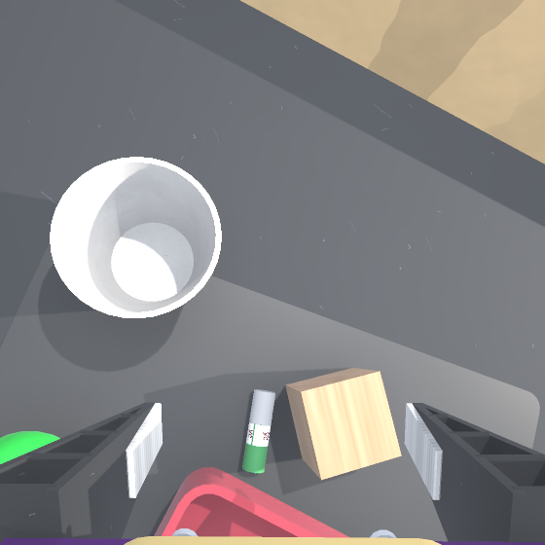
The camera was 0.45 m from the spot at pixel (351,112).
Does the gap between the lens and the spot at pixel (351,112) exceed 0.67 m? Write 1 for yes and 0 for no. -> 0
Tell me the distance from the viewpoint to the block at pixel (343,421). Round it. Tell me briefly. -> Depth: 0.33 m.
